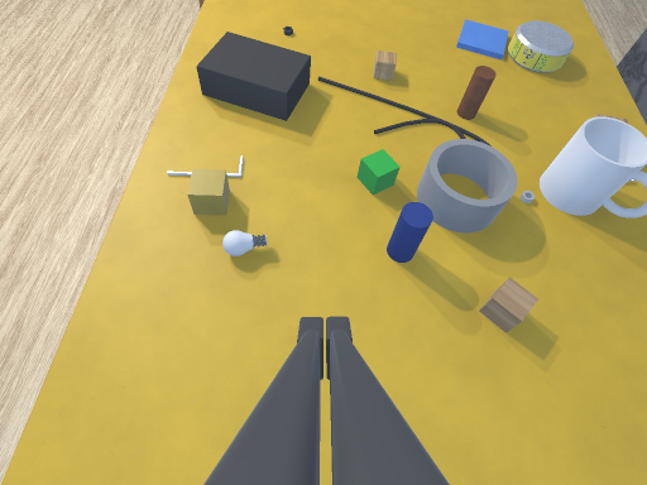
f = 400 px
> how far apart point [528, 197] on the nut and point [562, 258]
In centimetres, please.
Around 8.2 cm
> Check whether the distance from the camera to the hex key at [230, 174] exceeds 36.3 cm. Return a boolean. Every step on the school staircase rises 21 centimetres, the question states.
True
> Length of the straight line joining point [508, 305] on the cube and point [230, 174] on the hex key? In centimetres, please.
Around 31.3 cm
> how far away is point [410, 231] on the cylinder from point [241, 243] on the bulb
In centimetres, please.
Around 15.8 cm
